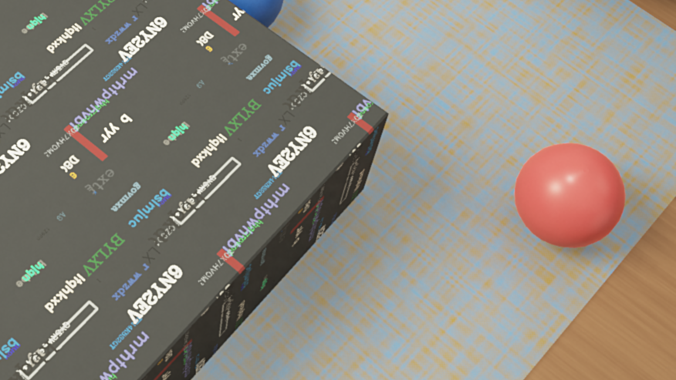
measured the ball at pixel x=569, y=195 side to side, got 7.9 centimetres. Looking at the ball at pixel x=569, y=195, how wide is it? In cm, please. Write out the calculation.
Real size ~ 7.9 cm (given)
There's nothing to calculate: the width is 7.9 cm.
